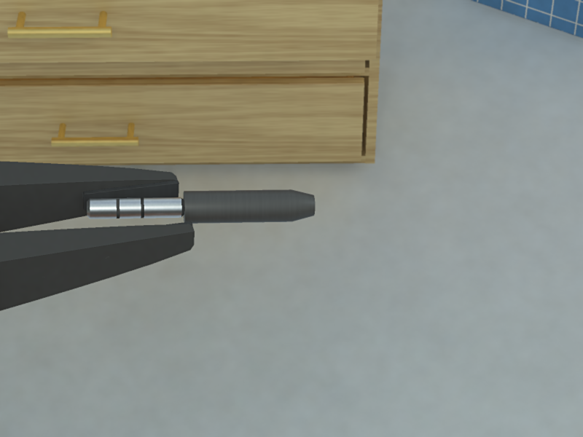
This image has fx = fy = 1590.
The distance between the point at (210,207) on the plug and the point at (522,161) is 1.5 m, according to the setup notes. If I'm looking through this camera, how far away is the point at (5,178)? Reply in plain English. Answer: The distance between the lens and the point at (5,178) is 0.485 m.
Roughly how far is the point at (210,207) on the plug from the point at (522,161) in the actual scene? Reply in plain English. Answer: The straight-line distance between the point at (210,207) on the plug and the point at (522,161) is 1.5 m.
